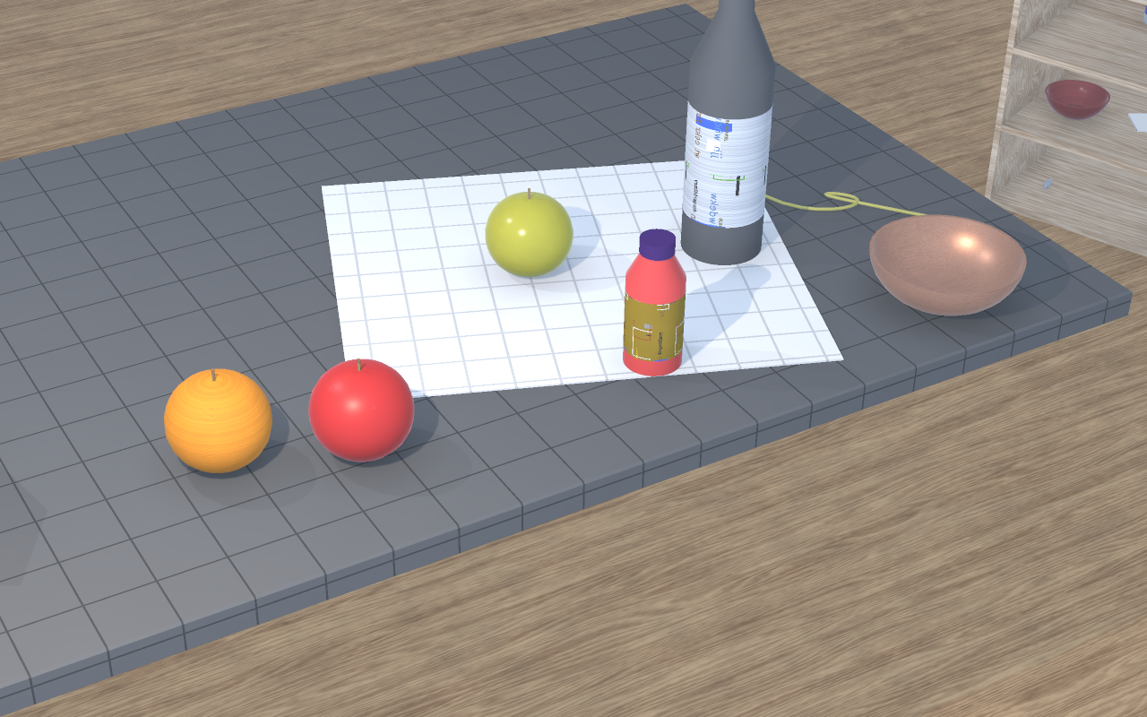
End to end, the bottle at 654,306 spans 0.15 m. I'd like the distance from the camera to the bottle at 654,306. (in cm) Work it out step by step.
Physical size = 15.0 cm (from the question)
Edges: (651, 376), (658, 229)
Apparent size = √((658 − 651)² + (376 − 229)²) = 147 px
Focal length ≈ 1930 px
Depth = focal length × physical size ÷ apparent size = 1930 × 15.0 ÷ 147 = 196.9 cm
